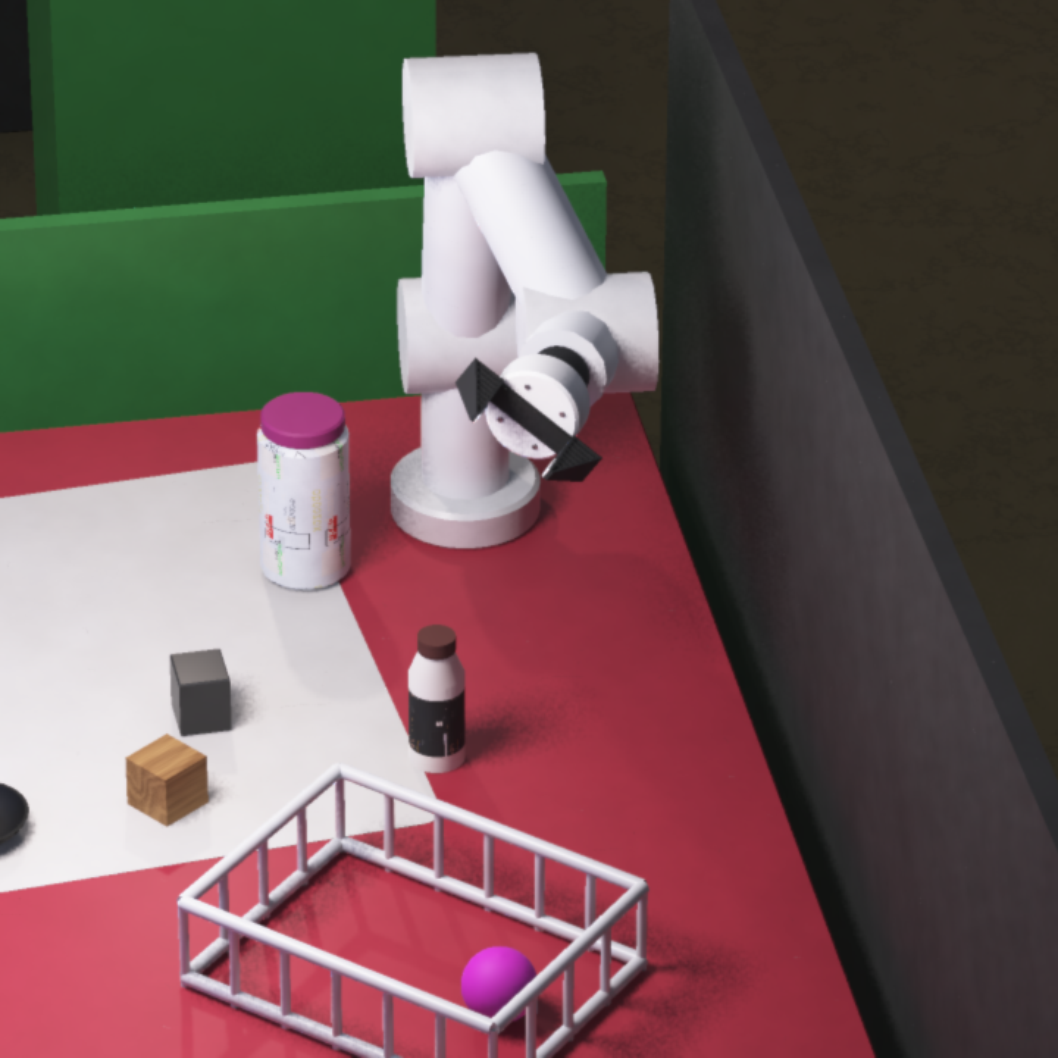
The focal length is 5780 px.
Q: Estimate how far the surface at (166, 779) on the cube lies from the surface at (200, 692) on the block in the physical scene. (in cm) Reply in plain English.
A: My estimate is 12 centimetres.
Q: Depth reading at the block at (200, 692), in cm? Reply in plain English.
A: Roughly 452 centimetres.
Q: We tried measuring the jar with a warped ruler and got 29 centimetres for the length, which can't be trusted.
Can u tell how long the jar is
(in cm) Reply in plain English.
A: Around 16 centimetres long.
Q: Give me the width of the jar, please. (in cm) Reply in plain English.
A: It measures about 7 centimetres.
